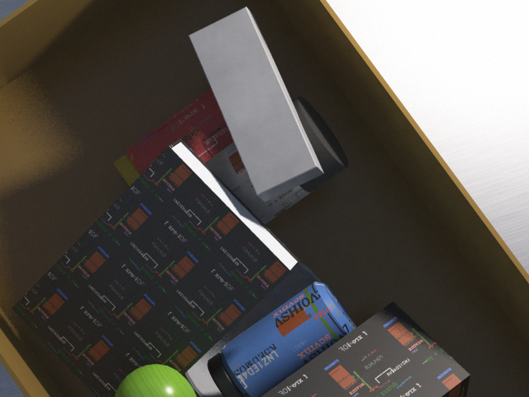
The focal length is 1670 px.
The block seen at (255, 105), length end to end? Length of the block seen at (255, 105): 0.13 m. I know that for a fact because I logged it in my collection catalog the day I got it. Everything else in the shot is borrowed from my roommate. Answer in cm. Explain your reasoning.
Physical size ≈ 13.0 cm, as given
So the length is 13.0 cm.
